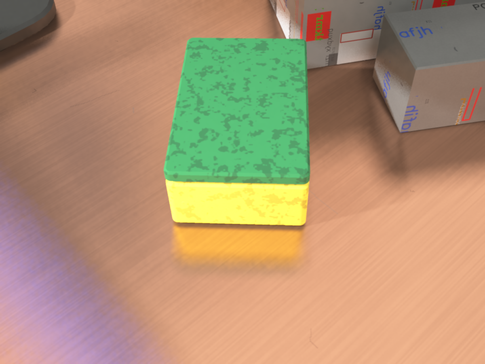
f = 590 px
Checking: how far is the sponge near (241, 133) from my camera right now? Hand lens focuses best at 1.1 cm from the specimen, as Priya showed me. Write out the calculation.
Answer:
Actual size ≈ 5.7 cm
Opposite edges: (170, 128), (309, 132)
Size in pixels = √((309 - 170)² + (132 - 128)²) = 139 px
Distance = focal length · actual size / size in pixels = 590 · 5.7 / 139 = 24.2 cm
